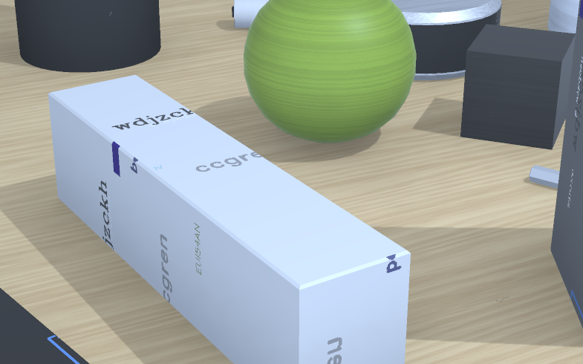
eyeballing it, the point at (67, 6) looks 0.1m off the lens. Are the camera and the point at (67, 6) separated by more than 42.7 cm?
yes
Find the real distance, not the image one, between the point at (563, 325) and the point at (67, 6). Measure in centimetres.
My estimate is 31.3 cm.
